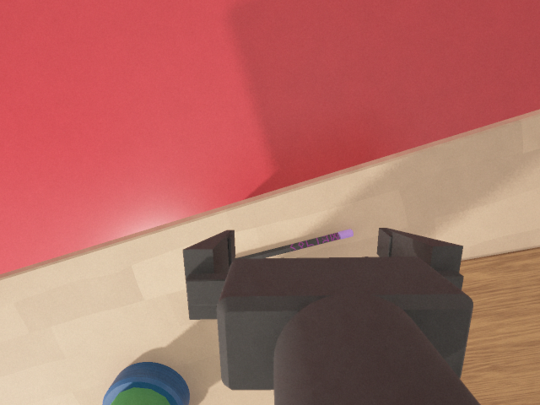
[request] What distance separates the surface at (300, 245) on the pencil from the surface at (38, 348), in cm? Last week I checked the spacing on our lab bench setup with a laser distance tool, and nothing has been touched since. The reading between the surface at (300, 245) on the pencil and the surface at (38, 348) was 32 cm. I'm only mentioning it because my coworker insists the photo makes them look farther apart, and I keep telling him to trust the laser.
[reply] 32 cm
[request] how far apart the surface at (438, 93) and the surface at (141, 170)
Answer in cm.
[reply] 105 cm
